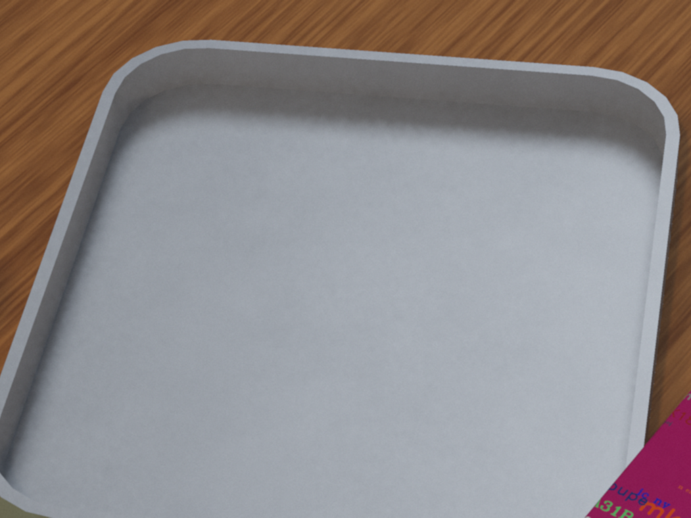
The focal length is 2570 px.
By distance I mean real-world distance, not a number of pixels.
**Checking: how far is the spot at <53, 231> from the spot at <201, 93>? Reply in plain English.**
Roughly 11.1 centimeters in a straight line.

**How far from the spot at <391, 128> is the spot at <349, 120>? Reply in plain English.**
I'd say 1.8 centimeters.

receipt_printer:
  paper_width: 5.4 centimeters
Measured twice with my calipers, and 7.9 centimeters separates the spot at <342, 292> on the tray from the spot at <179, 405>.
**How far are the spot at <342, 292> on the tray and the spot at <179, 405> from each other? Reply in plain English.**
I'll go with the given 7.9 centimeters.

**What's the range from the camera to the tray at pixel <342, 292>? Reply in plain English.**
That's 94.8 centimeters.

